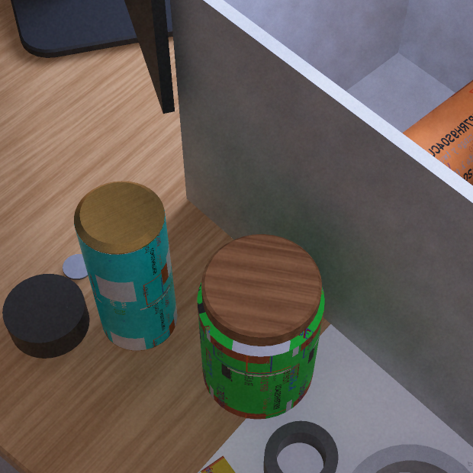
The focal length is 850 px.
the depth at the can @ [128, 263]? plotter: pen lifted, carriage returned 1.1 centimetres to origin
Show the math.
Physical size ≈ 5.1 cm
Edge pixels: (89, 276), (170, 254)
Apparent size = √((170 - 89)² + (276 - 254)²) = 84 px
Distance from the camera = focal length · physical size / apparent size = 850 · 5.1 / 84 = 51.6 cm
